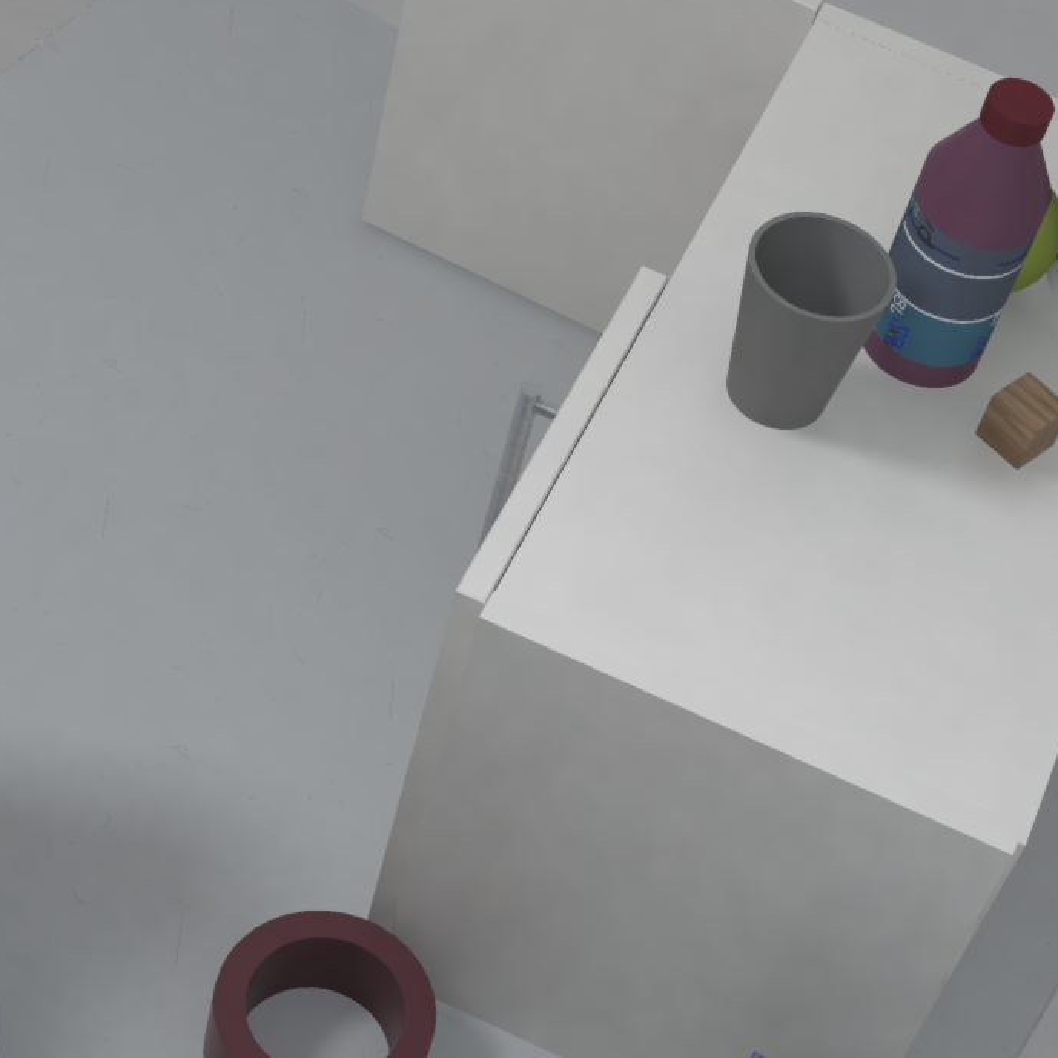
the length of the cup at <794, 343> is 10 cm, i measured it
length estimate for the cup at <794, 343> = 10 cm
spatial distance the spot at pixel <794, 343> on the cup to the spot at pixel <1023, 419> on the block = 13 cm
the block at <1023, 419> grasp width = 4 cm
